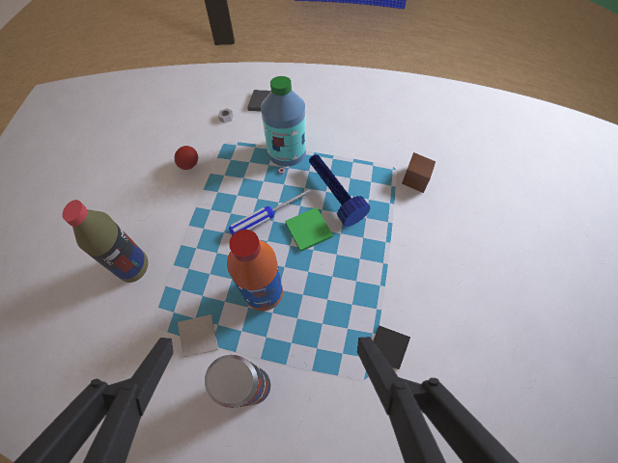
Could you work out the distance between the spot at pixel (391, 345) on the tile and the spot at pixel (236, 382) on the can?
22.9 centimeters
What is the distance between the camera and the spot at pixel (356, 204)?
49.1 centimeters
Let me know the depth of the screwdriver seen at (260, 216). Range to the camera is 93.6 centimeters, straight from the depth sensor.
93.6 centimeters
